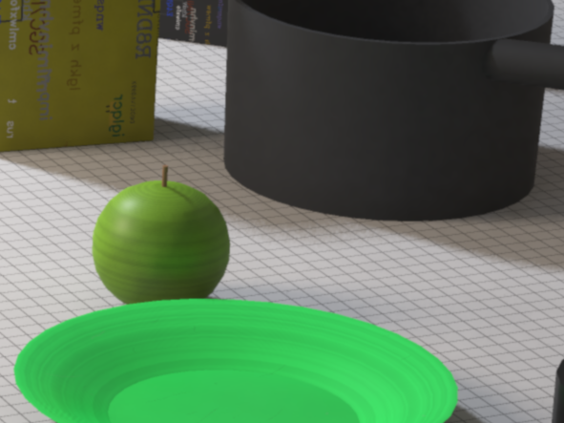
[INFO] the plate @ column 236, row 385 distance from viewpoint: 1.73 metres
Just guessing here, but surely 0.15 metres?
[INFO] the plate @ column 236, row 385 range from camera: 1.73 metres
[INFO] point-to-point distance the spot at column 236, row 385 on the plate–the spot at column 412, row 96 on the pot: 0.26 metres
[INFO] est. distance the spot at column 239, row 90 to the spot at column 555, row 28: 0.37 metres
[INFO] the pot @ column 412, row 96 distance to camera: 1.94 metres
